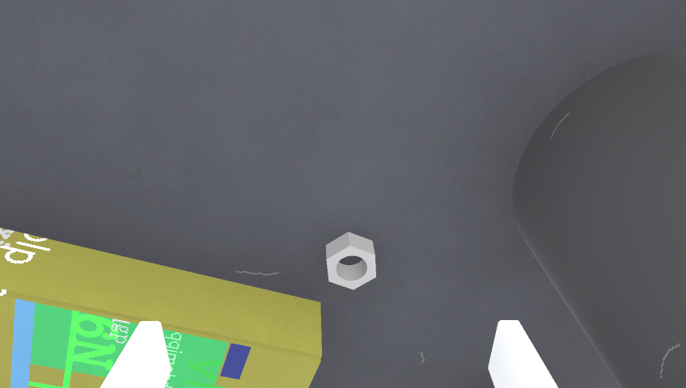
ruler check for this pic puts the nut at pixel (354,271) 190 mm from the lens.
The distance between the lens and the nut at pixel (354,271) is 190 mm.
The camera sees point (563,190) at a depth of 147 mm.
